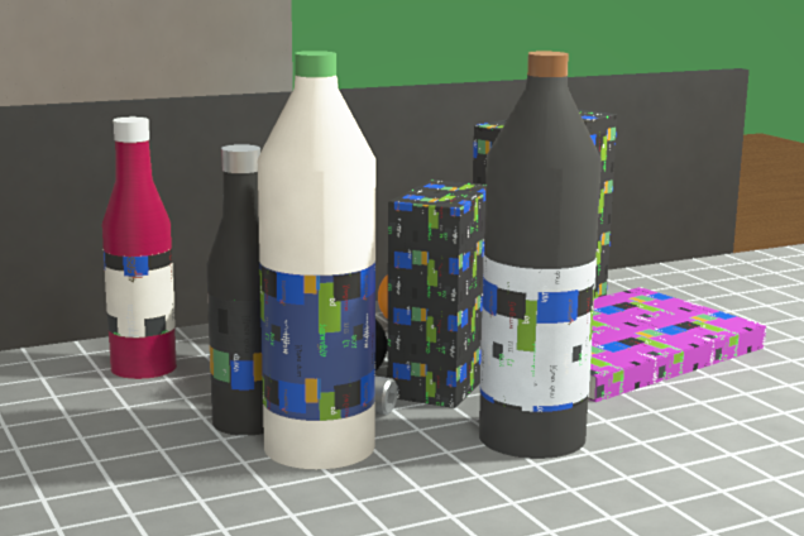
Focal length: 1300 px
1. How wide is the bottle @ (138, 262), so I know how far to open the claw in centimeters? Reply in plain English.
The bottle @ (138, 262) measures 6 centimetres across.
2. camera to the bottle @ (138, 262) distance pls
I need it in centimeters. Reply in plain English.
The depth of the bottle @ (138, 262) is 115 centimetres.
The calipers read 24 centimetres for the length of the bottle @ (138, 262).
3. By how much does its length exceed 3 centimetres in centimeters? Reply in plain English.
That comes to 21 centimetres.
